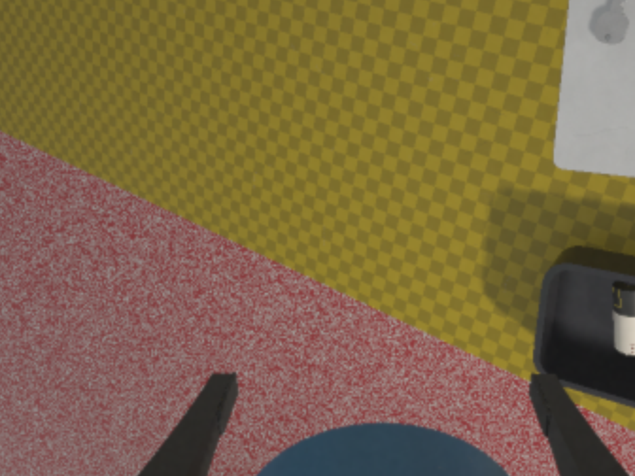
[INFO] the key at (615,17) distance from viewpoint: 36.4 centimeters
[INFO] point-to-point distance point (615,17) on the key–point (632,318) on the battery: 20.8 centimeters
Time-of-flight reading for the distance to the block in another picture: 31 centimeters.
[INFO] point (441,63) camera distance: 44.9 centimeters
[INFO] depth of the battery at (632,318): 39.2 centimeters
